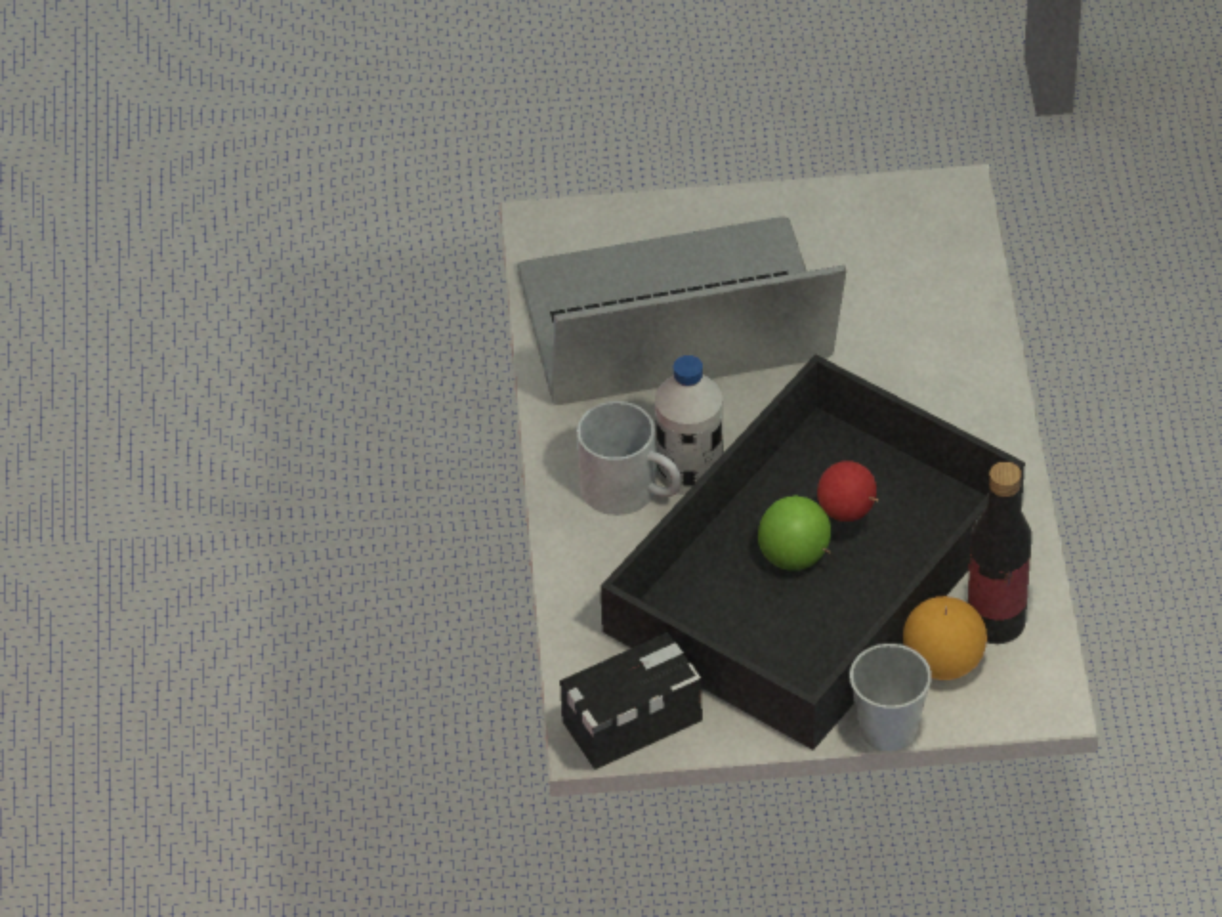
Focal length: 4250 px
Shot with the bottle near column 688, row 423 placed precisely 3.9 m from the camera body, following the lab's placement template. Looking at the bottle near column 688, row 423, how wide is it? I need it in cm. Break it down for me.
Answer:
Depth ≈ 390.0 cm (your figure)
Edge pixels: (655, 425), (722, 425)
Apparent size = 722 - 655 = 67 px
Actual size = depth · apparent size / focal length = 390.0 · 67 / 4250 = 6.1 cm
